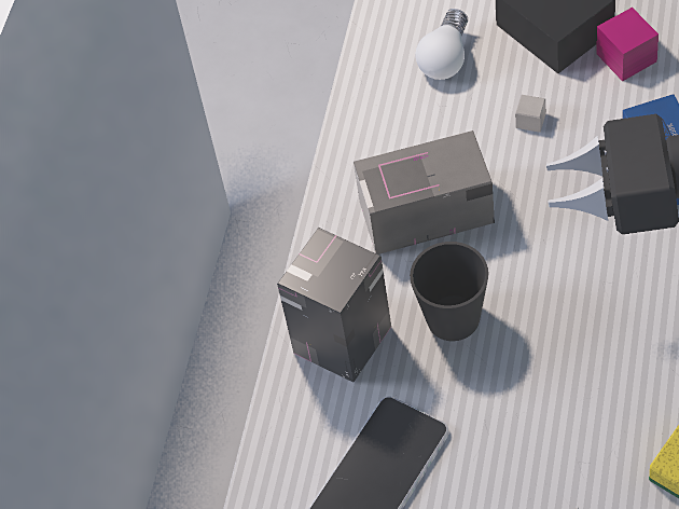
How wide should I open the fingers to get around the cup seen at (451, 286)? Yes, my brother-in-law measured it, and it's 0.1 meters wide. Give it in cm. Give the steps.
Physical size = 10.0 cm (as stated)
No estimate is needed, so the answer is 10.0 cm.
